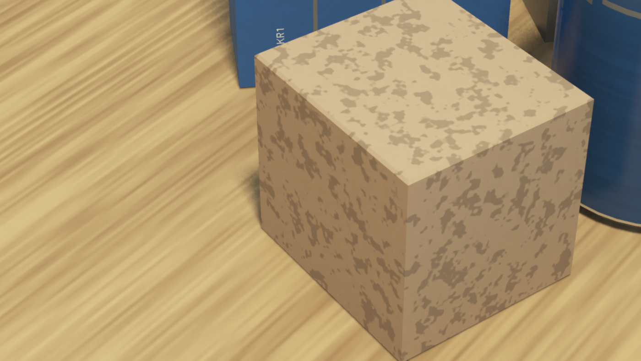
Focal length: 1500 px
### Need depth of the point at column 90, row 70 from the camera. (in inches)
19.9 inches.

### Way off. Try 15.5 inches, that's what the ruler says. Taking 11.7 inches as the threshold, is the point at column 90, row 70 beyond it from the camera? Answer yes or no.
Yes.

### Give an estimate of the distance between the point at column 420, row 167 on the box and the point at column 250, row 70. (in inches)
4.3 inches.

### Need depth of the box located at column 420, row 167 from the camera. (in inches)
11.1 inches.

